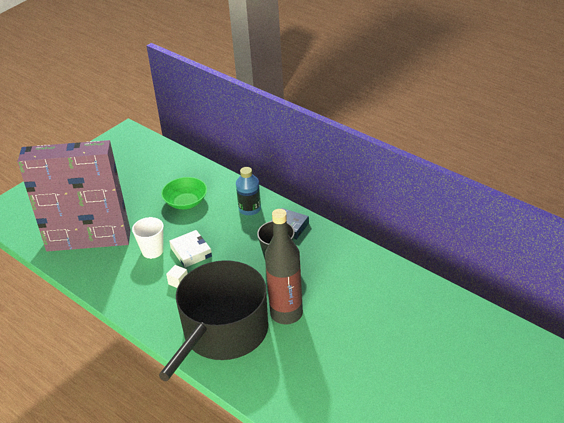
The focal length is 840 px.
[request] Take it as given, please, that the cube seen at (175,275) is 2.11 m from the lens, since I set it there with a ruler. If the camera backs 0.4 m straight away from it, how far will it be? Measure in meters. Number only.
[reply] 2.51
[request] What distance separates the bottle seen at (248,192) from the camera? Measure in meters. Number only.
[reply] 2.28
